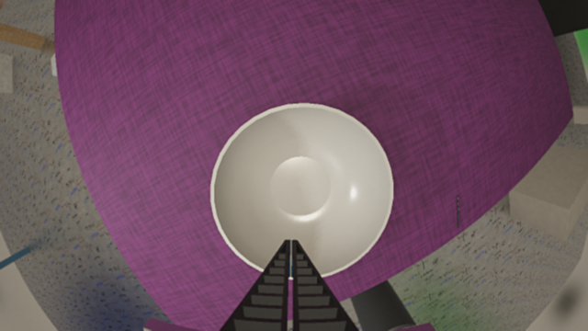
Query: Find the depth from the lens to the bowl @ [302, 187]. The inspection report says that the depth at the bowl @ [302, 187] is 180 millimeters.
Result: 180 millimeters
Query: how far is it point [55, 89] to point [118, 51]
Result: 1415 millimeters
